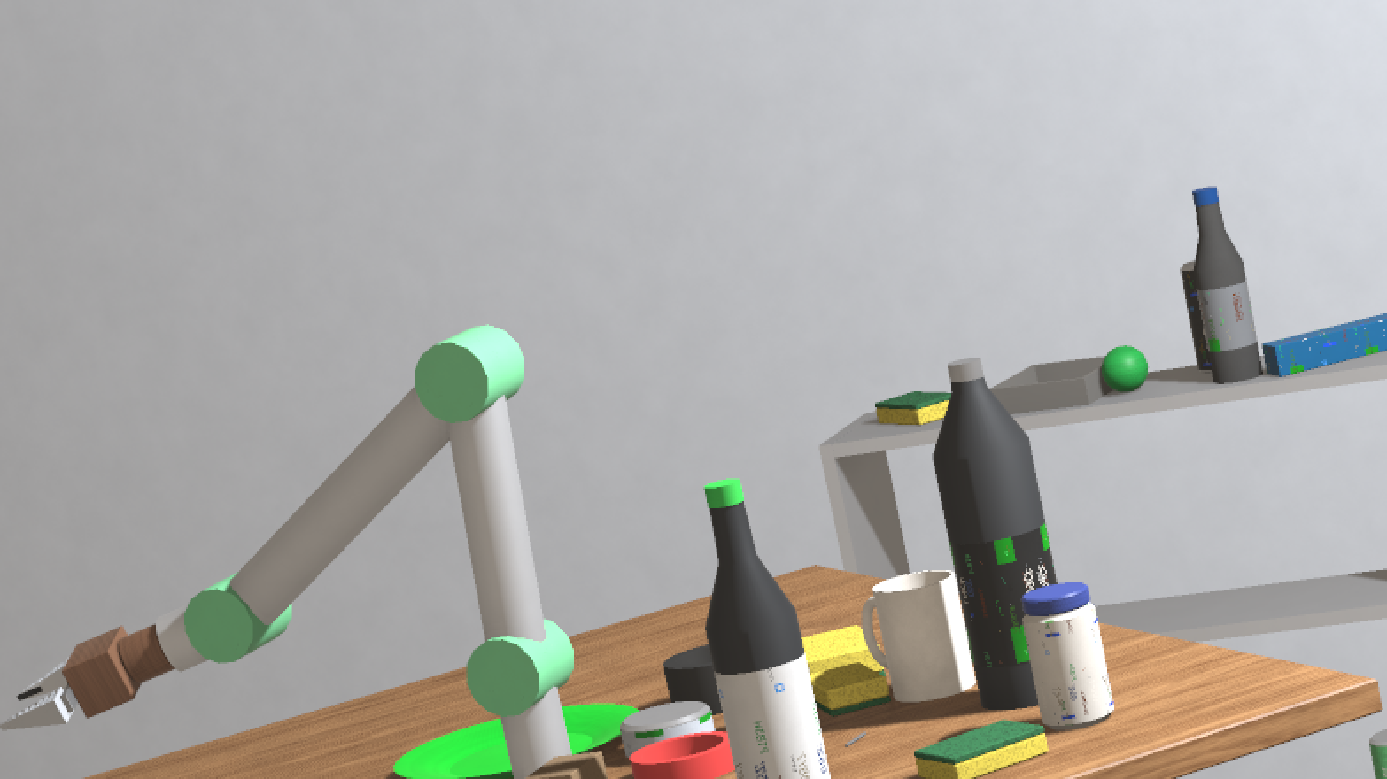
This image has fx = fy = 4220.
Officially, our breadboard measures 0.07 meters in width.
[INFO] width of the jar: 0.06 meters
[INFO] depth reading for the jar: 3.64 meters
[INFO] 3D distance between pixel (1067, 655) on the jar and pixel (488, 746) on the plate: 0.67 meters
